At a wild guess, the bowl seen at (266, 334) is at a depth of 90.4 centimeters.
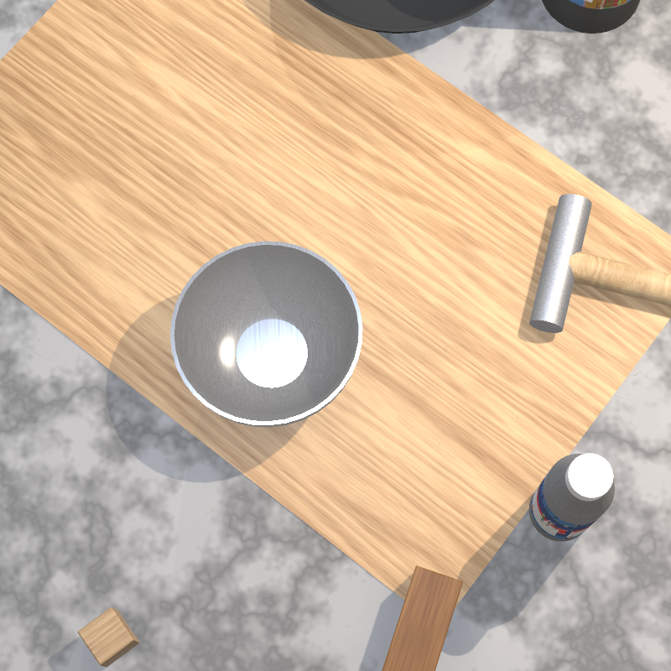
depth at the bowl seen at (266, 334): 105.5 centimeters.
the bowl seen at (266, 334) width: 14.3 centimeters.
